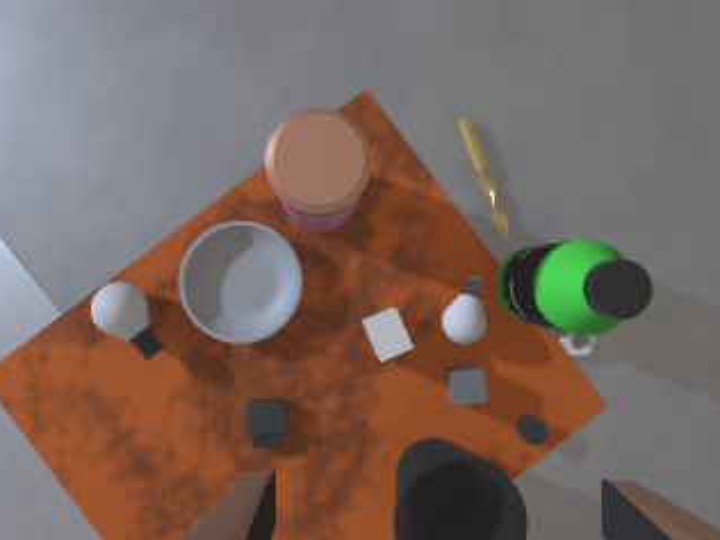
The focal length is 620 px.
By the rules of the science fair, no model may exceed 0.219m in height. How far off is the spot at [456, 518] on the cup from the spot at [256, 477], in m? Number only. 0.324
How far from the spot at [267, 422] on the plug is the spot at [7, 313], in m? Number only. 0.779
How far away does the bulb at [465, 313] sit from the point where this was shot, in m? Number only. 0.415
